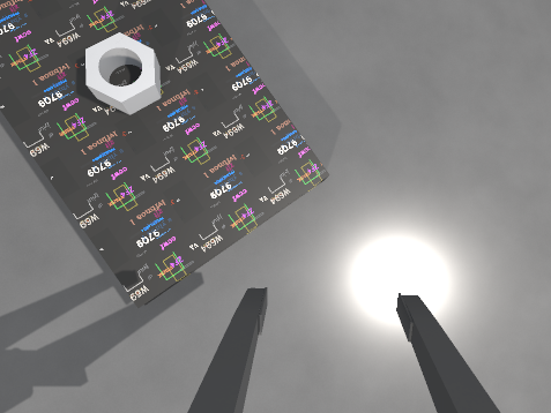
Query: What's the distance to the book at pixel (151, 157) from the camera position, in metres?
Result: 0.257
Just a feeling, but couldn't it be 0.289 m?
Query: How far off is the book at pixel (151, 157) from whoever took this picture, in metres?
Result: 0.257
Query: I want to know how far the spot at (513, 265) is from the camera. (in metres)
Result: 0.294
